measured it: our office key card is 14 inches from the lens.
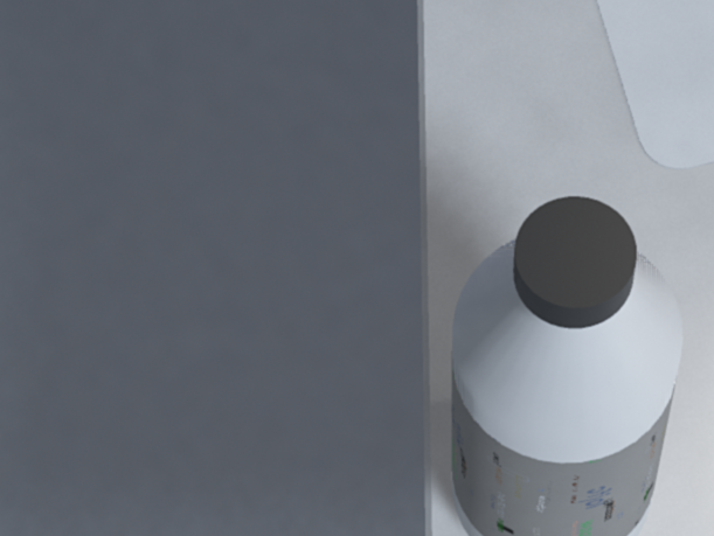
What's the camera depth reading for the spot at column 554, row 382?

approx. 27.8 inches

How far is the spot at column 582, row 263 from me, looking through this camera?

approx. 26.9 inches

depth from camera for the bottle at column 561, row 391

approx. 27.9 inches

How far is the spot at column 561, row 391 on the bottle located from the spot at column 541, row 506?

approx. 2.7 inches

